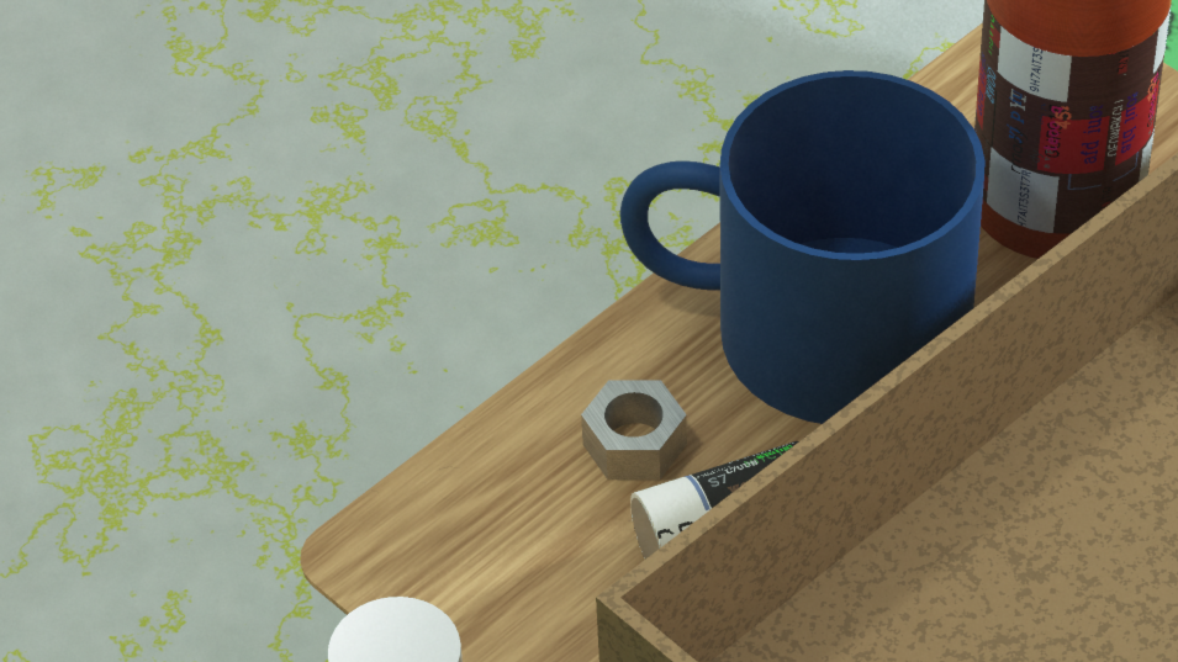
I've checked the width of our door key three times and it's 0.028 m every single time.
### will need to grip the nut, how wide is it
0.036 m

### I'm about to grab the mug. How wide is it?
0.109 m

